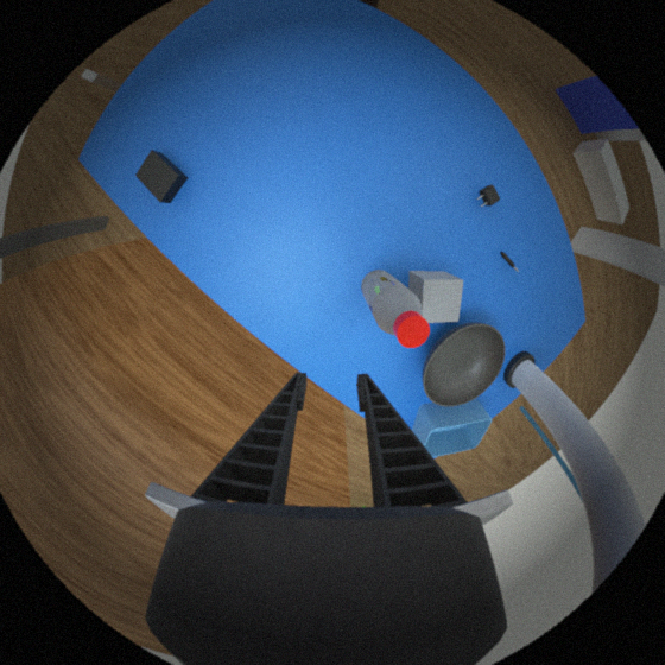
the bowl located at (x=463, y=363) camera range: 38.5 cm.
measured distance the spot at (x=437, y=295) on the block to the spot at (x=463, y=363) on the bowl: 19.4 cm.
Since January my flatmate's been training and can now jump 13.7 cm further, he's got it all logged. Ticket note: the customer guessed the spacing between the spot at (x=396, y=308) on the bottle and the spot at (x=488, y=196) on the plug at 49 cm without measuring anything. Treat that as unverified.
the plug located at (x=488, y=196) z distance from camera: 24.4 cm.
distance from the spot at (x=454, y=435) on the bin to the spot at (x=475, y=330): 27.3 cm.
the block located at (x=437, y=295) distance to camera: 27.1 cm.
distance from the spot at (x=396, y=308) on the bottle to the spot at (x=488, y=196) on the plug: 25.7 cm.
